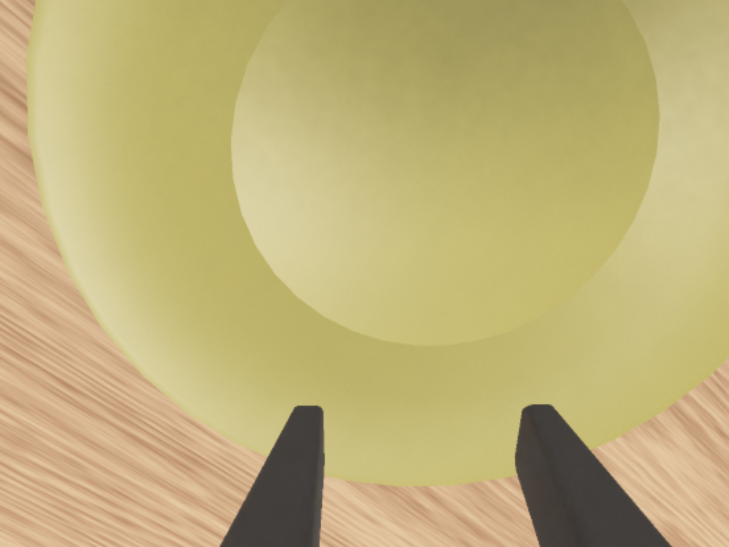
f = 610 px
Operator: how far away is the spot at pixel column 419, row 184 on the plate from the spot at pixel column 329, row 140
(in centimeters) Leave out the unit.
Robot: 3
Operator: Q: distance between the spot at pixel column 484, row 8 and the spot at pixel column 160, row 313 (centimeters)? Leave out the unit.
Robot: 12
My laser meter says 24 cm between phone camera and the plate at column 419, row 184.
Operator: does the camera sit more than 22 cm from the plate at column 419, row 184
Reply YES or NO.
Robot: YES
